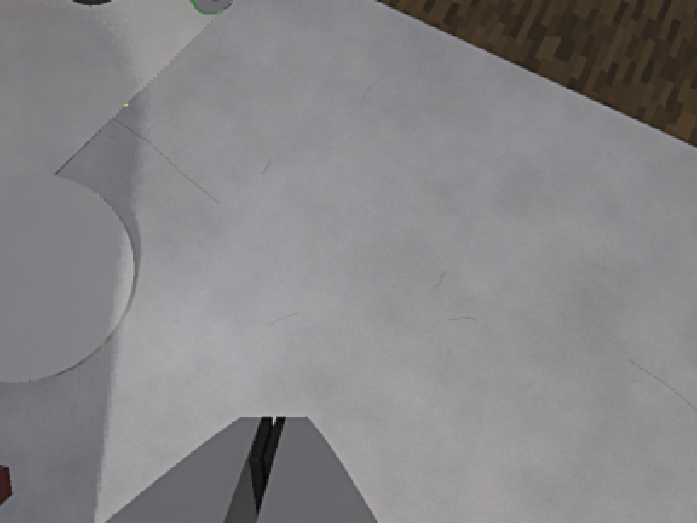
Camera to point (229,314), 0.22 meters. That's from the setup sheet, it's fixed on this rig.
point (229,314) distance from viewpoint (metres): 0.22
